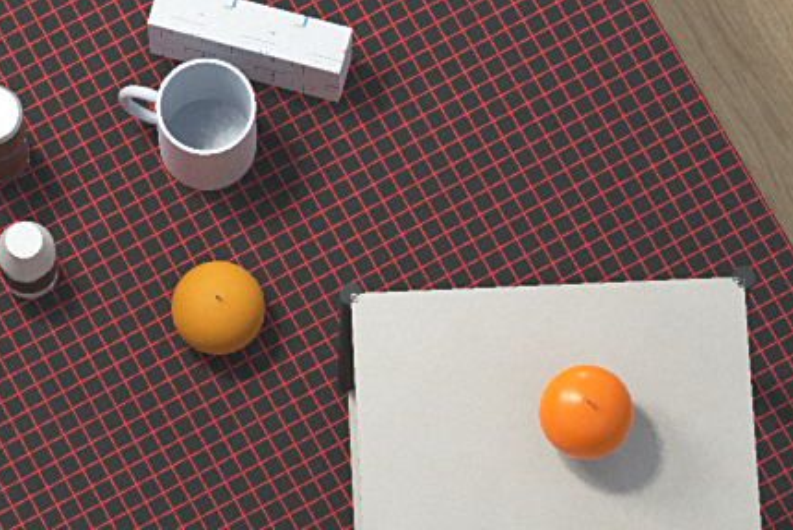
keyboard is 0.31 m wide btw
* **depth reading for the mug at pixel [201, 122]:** 4.53 m
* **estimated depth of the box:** 4.47 m
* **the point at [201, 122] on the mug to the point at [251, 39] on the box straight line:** 0.11 m
